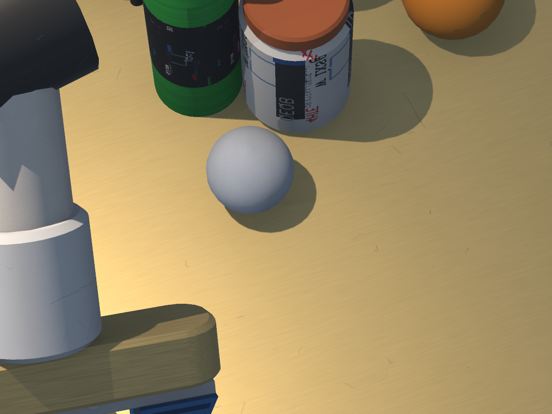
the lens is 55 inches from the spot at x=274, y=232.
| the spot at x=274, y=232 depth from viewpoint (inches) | 55 |
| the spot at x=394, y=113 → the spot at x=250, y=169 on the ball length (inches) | 6 |
